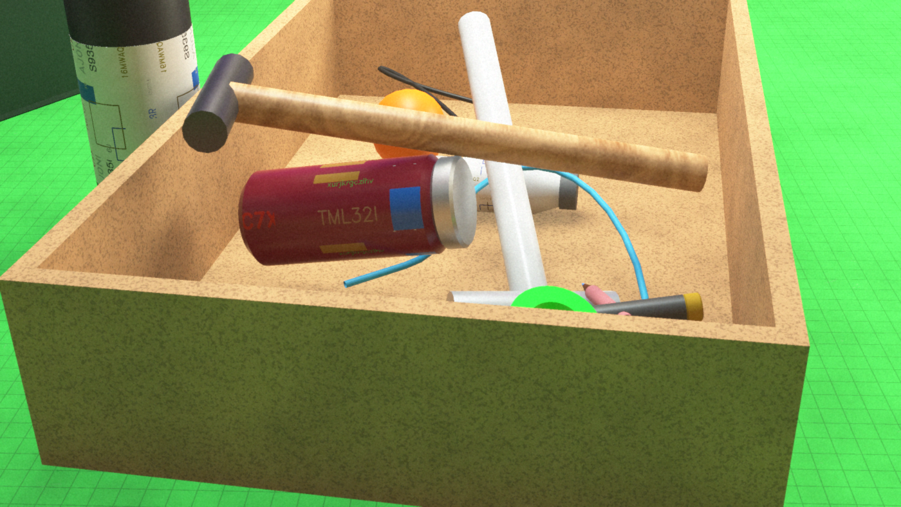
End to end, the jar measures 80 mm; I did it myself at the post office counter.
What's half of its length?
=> 40 mm.
